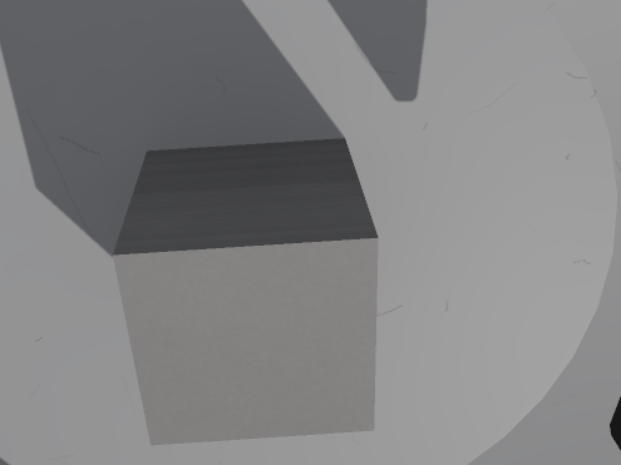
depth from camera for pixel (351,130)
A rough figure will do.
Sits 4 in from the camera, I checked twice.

4 in

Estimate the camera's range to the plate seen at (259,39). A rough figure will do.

4 in

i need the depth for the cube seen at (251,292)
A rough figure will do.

3 in

